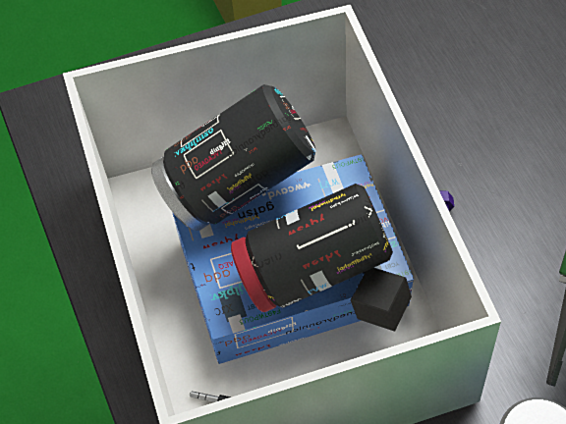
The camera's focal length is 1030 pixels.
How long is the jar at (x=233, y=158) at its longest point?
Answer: My estimate is 0.154m.
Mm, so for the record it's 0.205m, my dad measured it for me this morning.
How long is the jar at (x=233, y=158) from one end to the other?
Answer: According to the information above, 0.205m.
